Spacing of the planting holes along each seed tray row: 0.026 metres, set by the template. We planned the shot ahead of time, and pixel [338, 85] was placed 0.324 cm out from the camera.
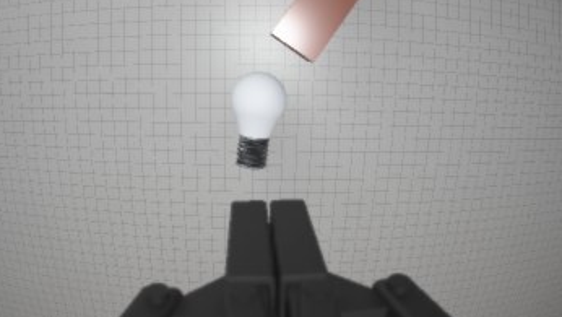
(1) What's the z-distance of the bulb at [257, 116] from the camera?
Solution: 0.283 metres
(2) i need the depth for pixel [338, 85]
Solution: 0.324 cm can't be right. It looks like about 0.324 metres.
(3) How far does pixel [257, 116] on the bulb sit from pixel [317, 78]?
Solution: 0.072 metres
